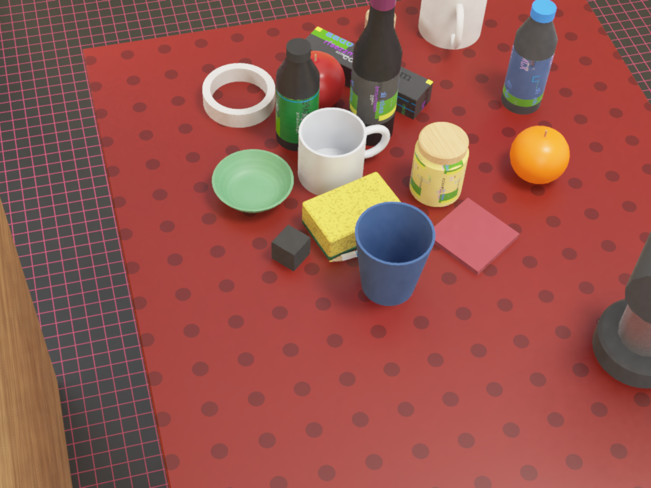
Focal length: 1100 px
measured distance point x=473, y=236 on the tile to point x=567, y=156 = 0.5 ft
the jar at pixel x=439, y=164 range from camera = 4.3 ft
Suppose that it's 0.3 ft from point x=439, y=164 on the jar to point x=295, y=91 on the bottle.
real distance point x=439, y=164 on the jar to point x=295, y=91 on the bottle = 0.3 ft
